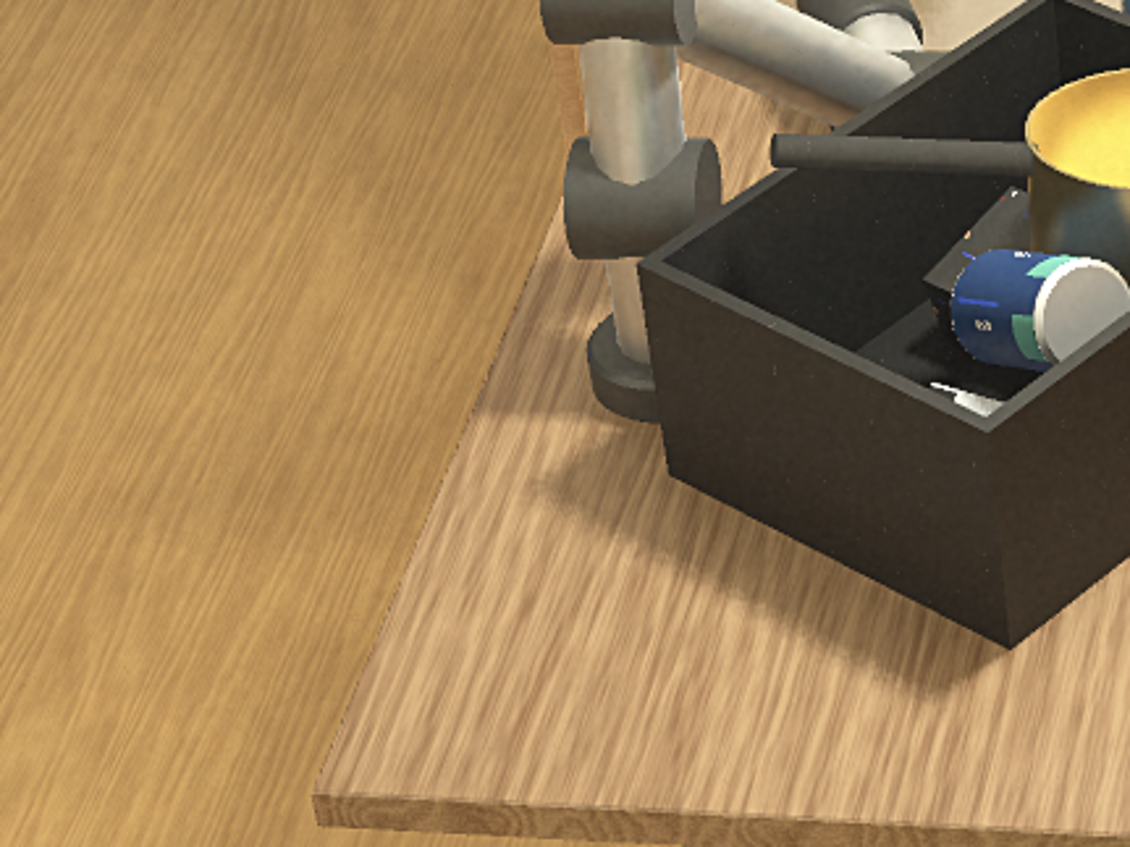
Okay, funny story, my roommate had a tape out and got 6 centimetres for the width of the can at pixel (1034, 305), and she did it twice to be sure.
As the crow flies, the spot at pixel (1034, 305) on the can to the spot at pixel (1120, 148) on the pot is 20 centimetres.
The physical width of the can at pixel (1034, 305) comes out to 6 centimetres.
